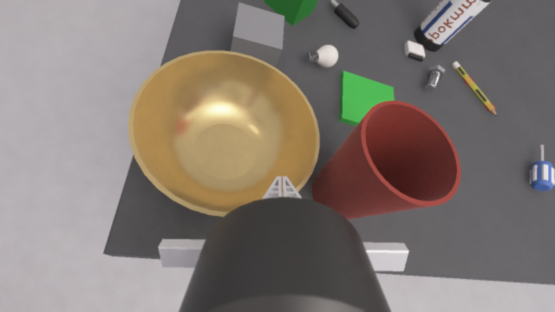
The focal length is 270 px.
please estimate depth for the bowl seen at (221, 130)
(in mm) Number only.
254

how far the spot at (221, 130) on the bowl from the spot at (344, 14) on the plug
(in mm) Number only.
254

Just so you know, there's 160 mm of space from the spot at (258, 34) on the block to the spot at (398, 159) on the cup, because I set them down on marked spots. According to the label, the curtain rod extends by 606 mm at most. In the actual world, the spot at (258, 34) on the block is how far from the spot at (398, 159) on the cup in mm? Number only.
160

